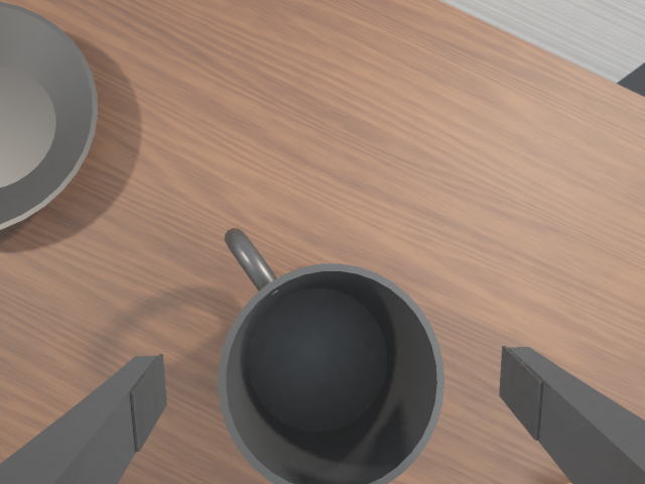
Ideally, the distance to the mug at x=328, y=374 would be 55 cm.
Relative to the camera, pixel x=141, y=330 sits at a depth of 26.7 cm.
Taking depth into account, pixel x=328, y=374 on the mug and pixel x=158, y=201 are 14.8 cm apart.
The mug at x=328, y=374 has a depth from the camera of 26.6 cm.
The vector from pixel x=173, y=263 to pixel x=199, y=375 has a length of 6.8 cm.
